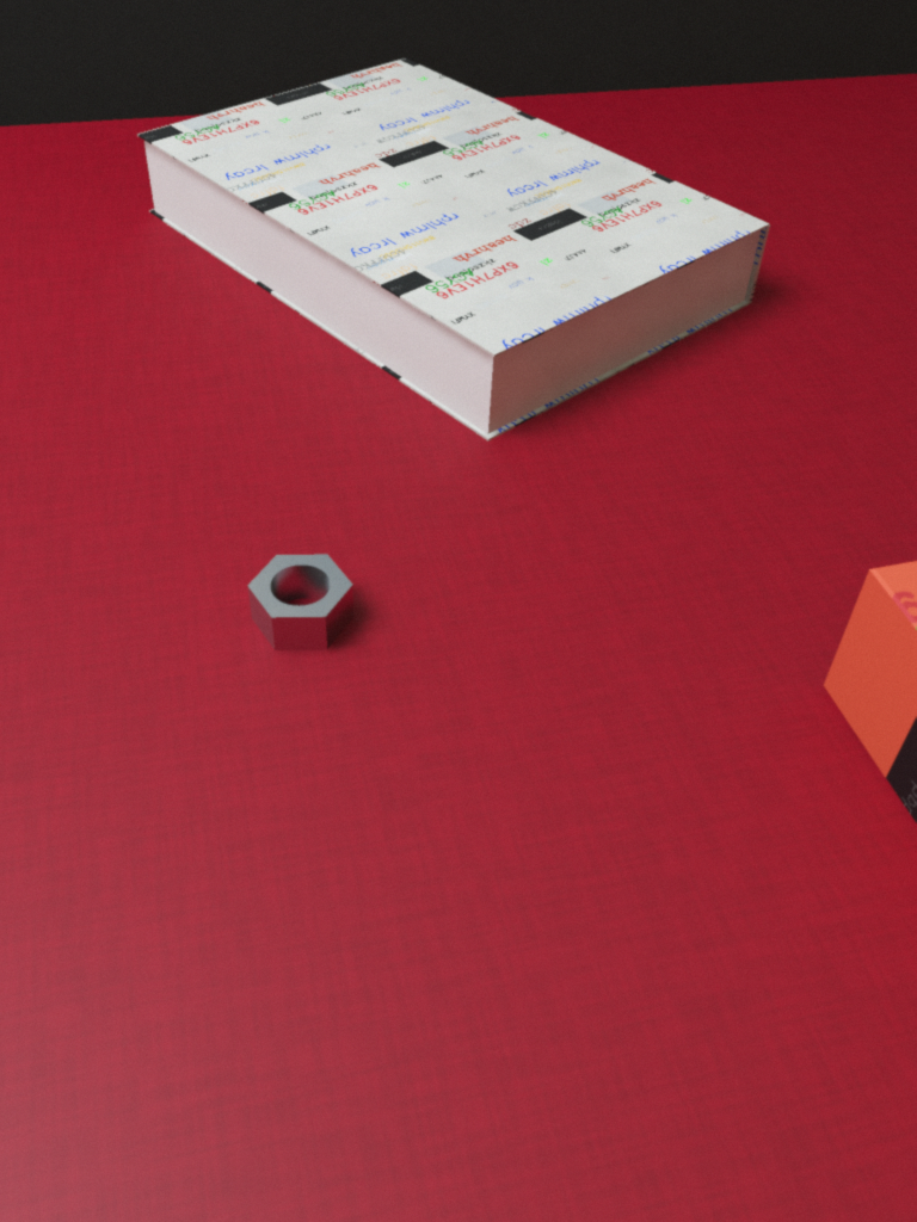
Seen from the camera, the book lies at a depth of 43.3 cm.
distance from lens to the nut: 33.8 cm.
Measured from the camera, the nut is 33.8 cm away.
